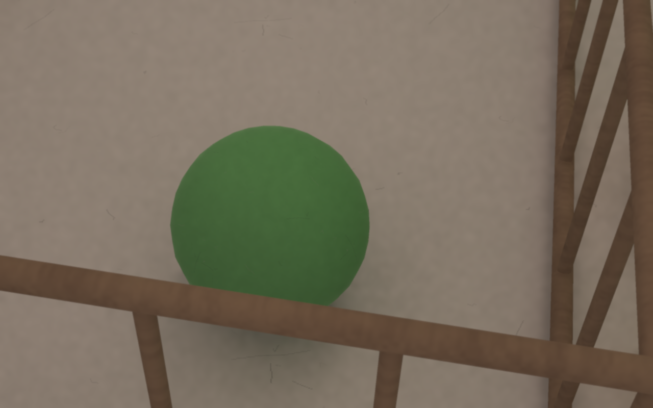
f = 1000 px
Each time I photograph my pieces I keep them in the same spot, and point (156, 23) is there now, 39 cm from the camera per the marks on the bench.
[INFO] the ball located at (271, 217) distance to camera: 25.5 cm
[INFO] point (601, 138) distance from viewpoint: 26 cm
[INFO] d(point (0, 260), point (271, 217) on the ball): 8.7 cm
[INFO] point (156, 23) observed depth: 39 cm
